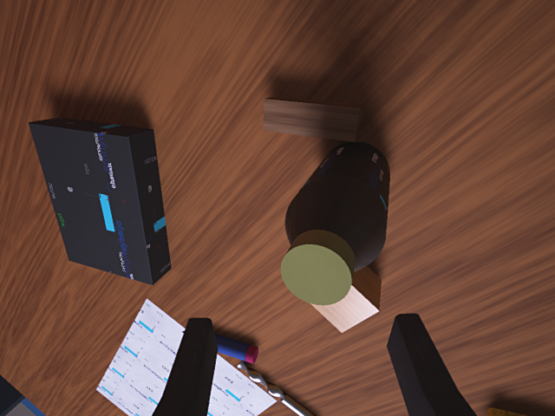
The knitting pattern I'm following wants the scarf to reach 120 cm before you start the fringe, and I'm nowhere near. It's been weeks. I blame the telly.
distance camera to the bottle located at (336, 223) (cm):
14
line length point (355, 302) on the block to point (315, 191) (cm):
12.9
